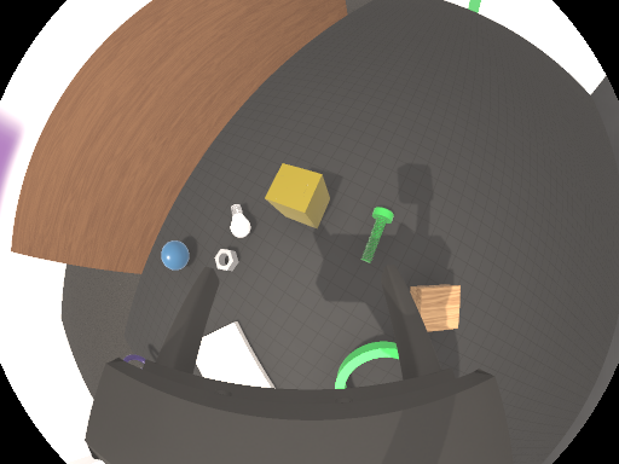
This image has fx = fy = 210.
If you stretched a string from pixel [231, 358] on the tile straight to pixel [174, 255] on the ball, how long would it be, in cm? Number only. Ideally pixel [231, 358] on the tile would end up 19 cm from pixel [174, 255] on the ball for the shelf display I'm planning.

15.3

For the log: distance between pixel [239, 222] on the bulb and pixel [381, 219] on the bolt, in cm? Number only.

16

